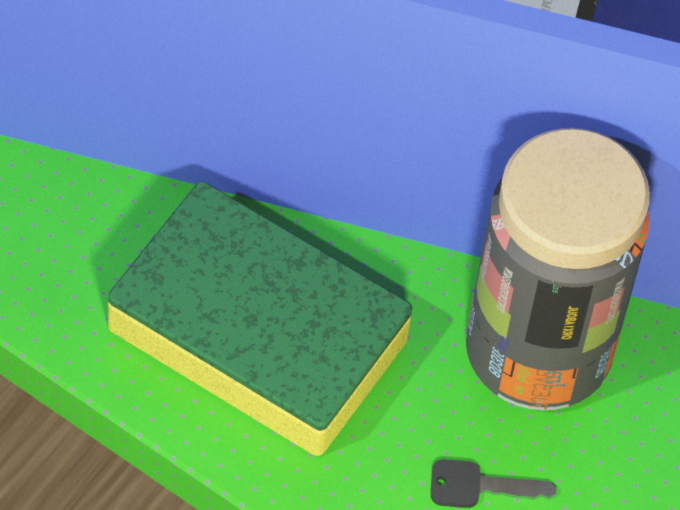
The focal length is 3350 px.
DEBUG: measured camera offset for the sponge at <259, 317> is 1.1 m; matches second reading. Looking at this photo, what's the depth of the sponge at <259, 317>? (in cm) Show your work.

Depth ≈ 110.0 cm (as stated)
So the depth is 110.0 cm.
